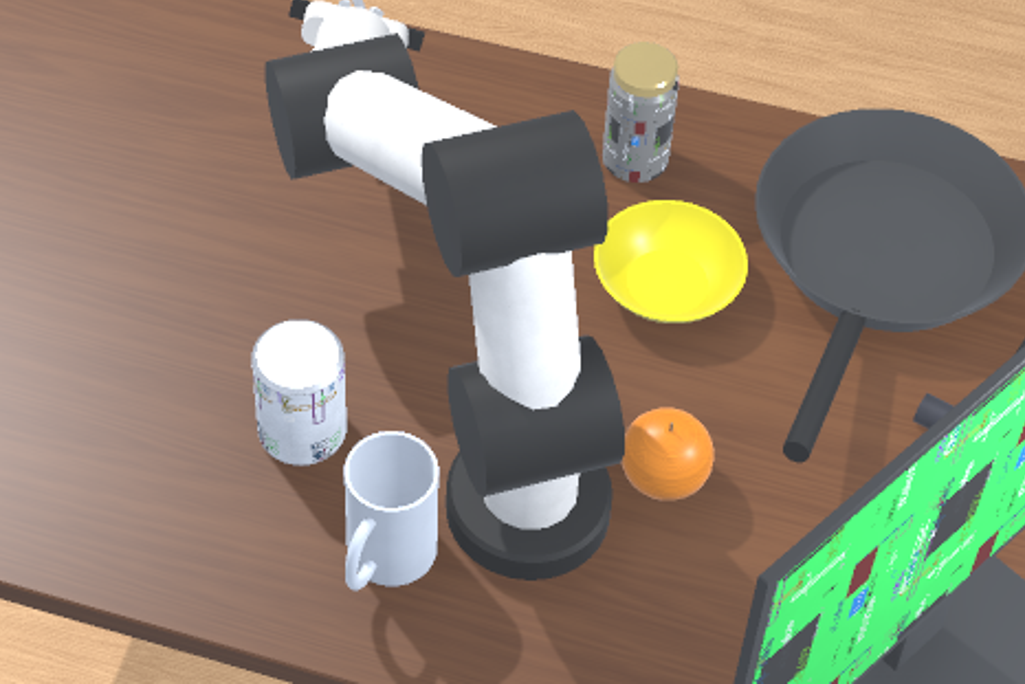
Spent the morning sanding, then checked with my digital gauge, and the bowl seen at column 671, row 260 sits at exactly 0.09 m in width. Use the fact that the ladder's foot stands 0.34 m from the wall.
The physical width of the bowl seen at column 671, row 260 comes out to 0.09 m.
